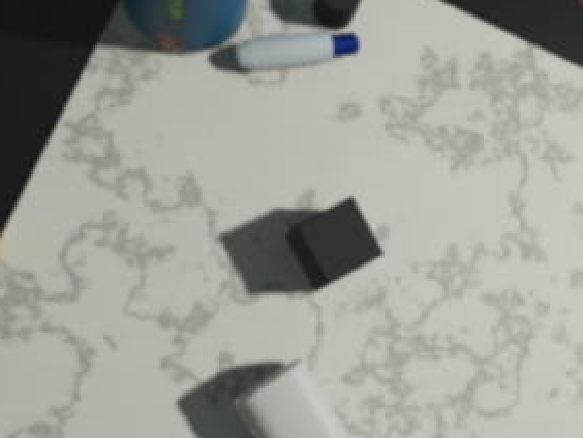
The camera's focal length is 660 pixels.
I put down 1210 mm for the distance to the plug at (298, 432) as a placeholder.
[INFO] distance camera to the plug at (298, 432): 253 mm.
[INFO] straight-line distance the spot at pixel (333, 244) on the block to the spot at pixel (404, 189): 58 mm.
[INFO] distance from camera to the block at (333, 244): 267 mm.
